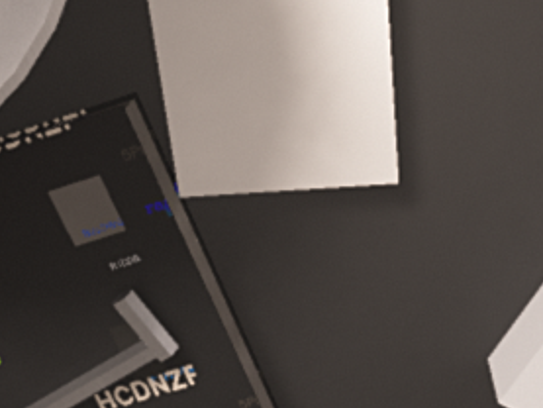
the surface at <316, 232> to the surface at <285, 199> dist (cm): 2
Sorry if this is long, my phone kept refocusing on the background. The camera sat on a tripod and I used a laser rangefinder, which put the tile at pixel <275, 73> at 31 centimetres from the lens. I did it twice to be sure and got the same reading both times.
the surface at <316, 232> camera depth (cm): 34
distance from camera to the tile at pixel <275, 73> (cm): 31
